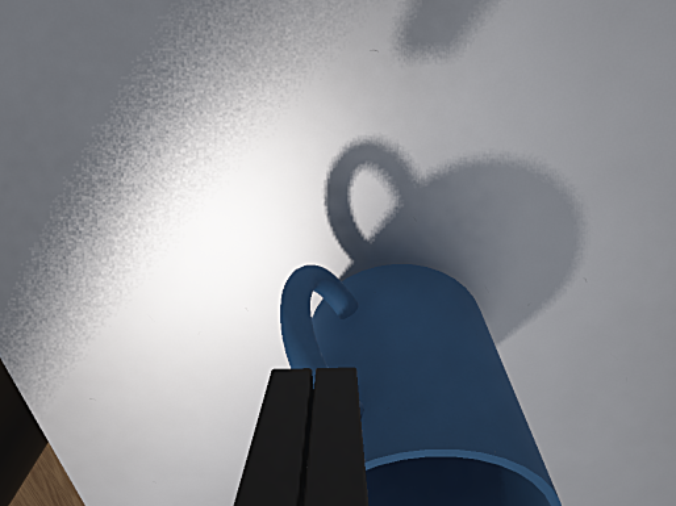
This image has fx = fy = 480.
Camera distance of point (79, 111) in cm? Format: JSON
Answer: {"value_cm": 18.2}
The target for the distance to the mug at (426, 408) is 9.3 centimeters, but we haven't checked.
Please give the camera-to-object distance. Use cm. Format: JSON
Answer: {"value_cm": 14.6}
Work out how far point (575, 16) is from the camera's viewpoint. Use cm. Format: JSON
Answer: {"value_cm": 16.3}
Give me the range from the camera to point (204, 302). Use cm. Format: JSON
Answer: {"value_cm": 22.7}
